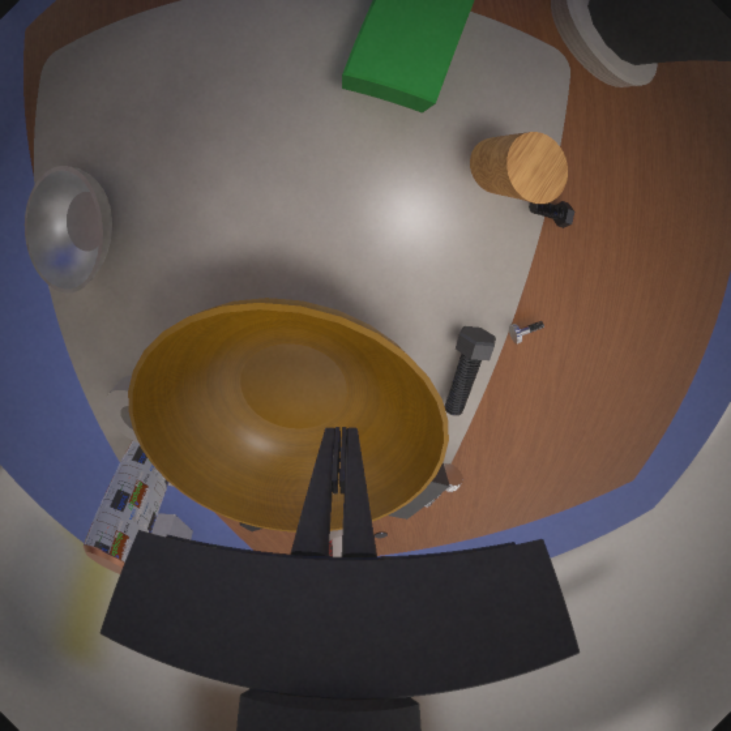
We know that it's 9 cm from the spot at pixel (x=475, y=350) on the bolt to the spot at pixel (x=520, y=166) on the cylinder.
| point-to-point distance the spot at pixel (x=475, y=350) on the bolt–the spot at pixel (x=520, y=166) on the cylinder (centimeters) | 9 |
